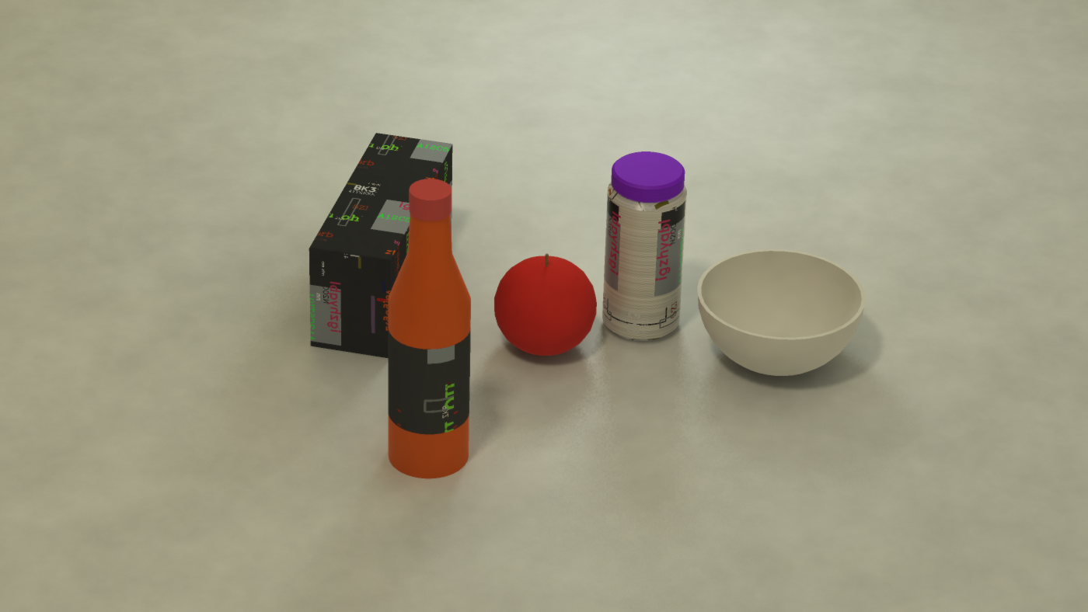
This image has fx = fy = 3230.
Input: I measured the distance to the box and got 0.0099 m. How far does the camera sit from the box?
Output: I think there's been a mix-up: it looks like 2.49 m, not 0.0099 m.
